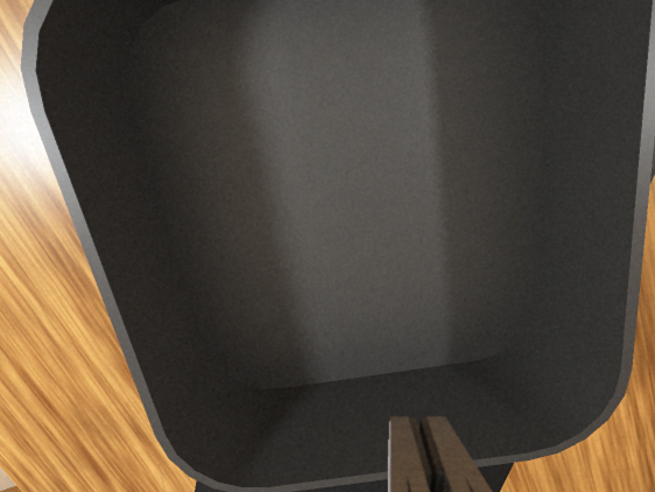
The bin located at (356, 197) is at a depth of 26 centimeters.
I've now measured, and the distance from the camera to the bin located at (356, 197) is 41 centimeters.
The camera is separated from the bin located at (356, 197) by 41 centimeters.
